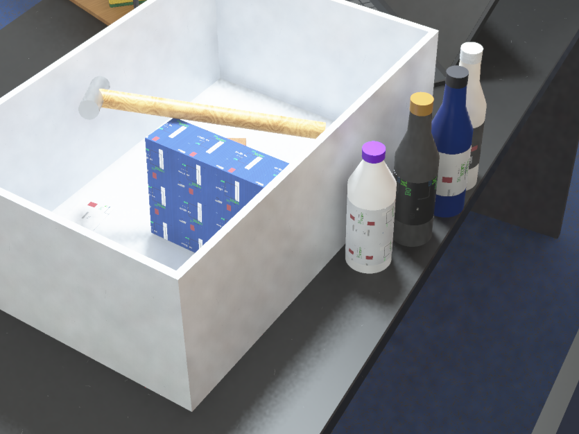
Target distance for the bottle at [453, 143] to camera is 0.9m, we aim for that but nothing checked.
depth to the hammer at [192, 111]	1.5m
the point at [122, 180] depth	1.6m
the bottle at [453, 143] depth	1.5m
